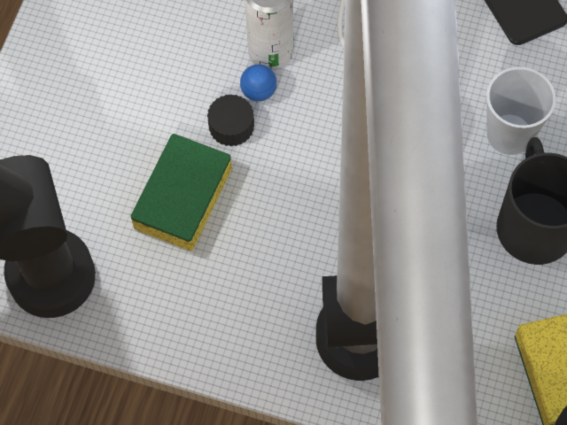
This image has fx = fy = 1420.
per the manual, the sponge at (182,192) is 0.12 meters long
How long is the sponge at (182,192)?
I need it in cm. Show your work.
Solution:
Physical size = 12.0 cm (your figure)
No estimate is needed, so the answer is 12.0 cm.
